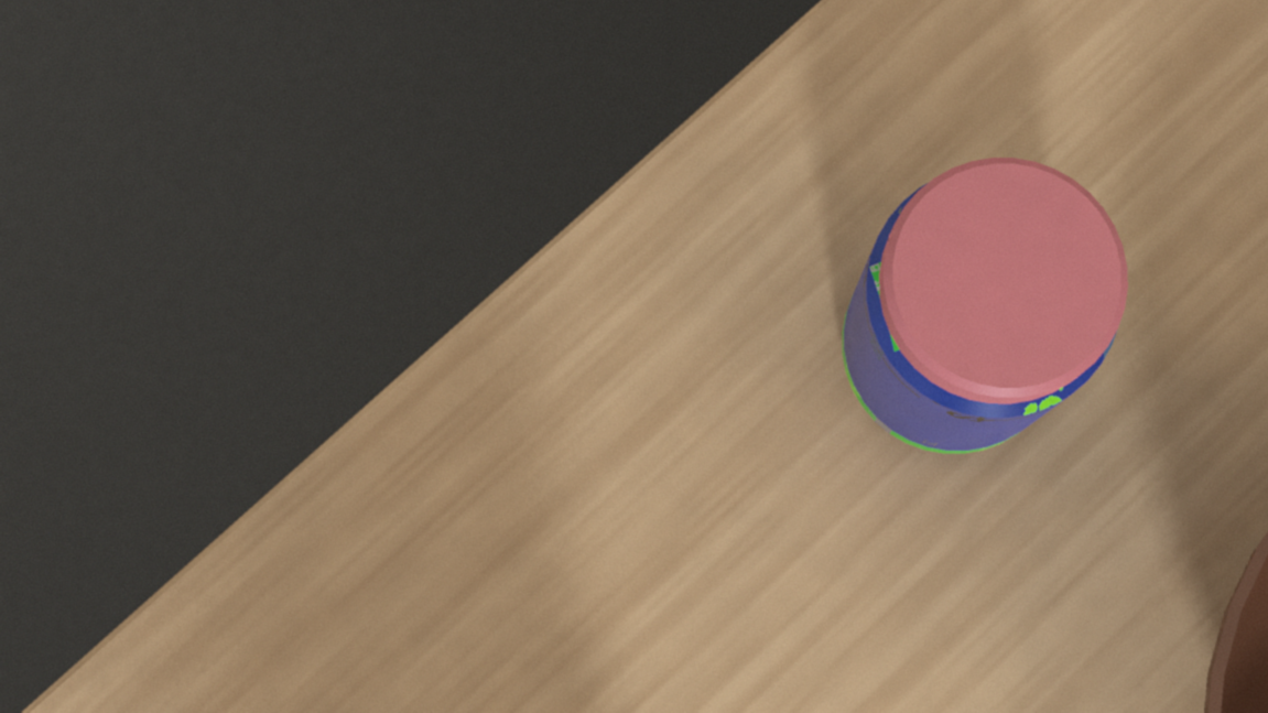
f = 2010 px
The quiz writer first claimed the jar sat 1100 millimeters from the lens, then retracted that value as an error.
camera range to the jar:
470 millimeters
